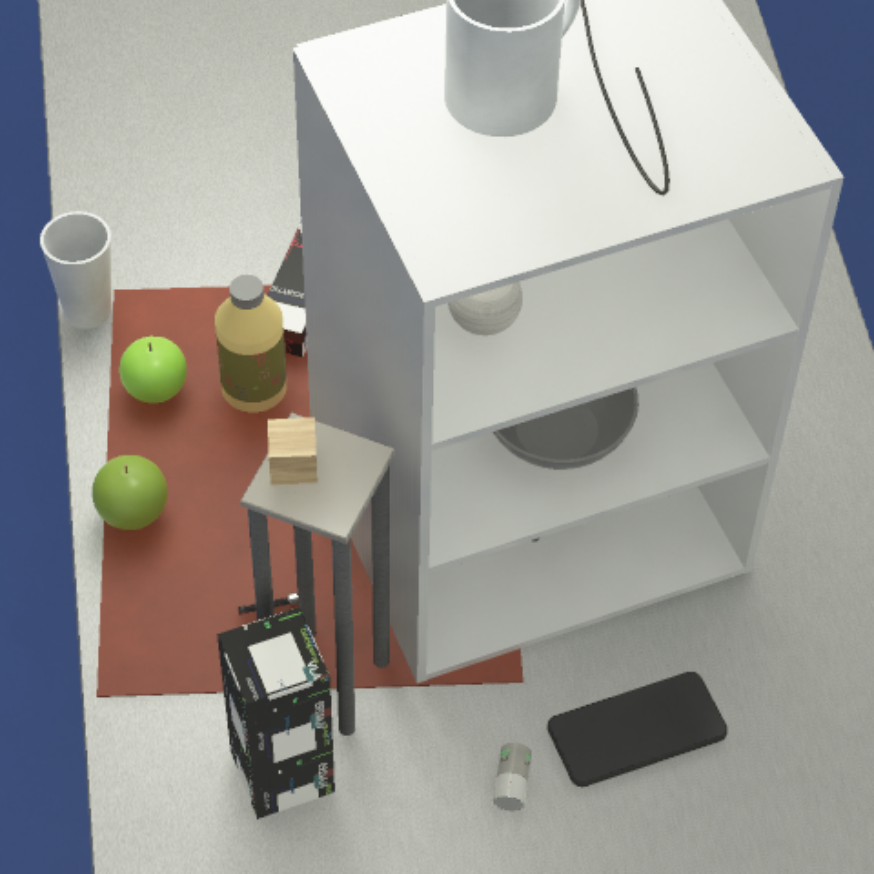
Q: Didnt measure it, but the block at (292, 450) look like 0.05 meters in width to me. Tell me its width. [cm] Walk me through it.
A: Depth: about 167.0 cm
Opposite edges: (268, 450), (315, 450)
Span in pixels = 315 - 268 = 47 px
Focal length: about 2270 px
True span = depth * span in pixels / focal length = 167.0 * 47 / 2270 = 3.5 cm
